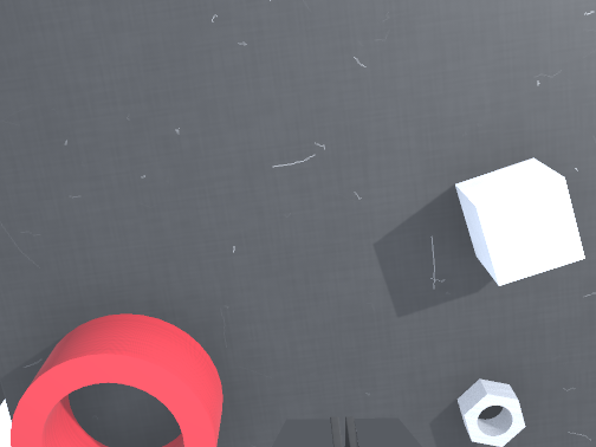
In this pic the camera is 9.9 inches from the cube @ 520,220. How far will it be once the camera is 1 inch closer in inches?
That comes to 8.9 inches.
